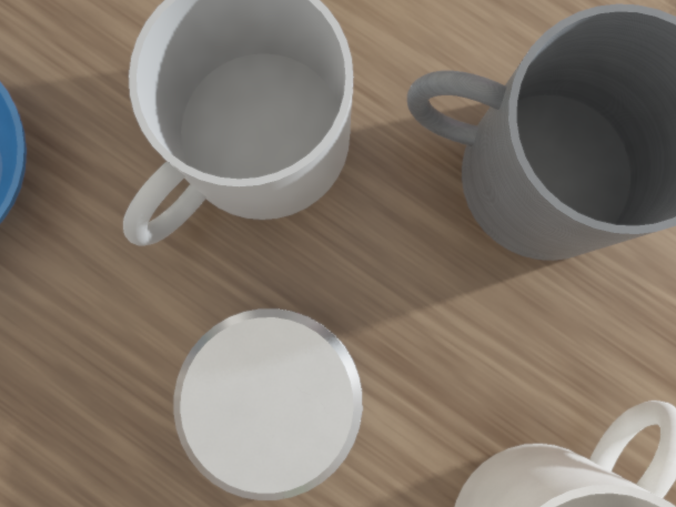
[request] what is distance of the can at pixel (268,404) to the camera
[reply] 12 in.
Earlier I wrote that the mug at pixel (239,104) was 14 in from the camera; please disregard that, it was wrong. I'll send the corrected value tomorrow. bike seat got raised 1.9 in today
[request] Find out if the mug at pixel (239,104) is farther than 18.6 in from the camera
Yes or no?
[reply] No.
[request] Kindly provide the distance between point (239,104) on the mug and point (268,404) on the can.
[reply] 6 in.
